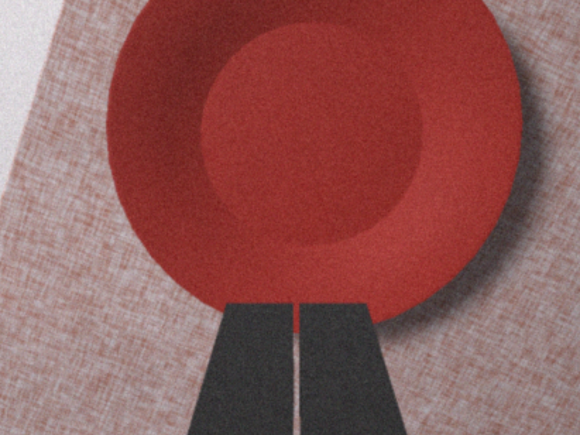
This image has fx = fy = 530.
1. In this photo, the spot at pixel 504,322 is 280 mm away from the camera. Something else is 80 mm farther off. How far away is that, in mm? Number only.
360
